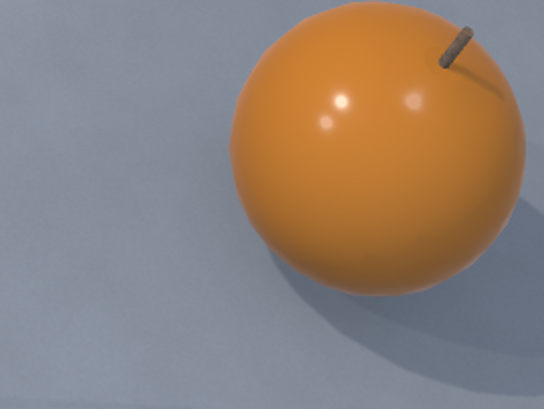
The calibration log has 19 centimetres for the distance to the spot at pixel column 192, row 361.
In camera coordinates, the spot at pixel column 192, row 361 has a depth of 19 centimetres.
